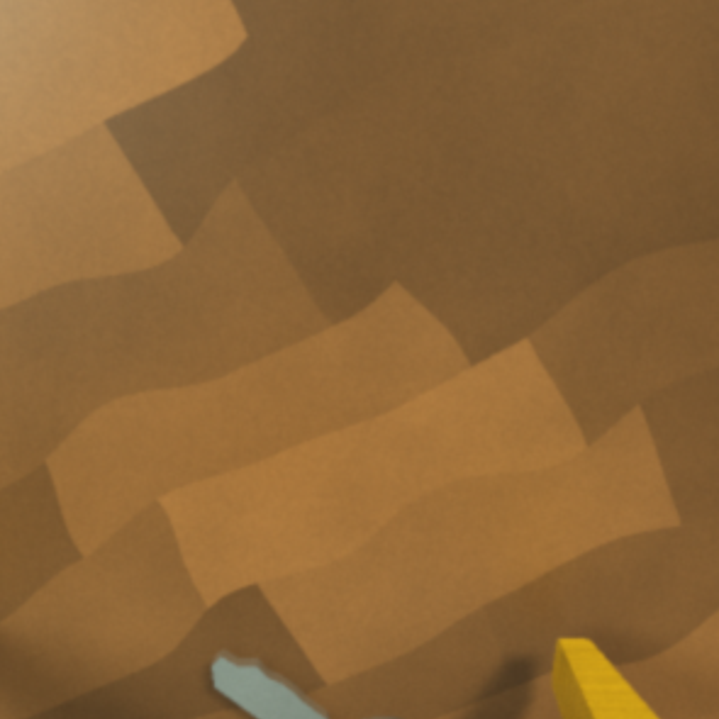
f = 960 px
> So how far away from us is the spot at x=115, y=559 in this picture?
about 148 millimetres
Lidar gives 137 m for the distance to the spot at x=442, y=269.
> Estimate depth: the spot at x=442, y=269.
It looks closer to 137 millimetres, so I'd double-check that 137 m.
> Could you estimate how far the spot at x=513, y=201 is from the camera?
about 135 millimetres
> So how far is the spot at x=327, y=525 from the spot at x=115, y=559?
about 34 millimetres
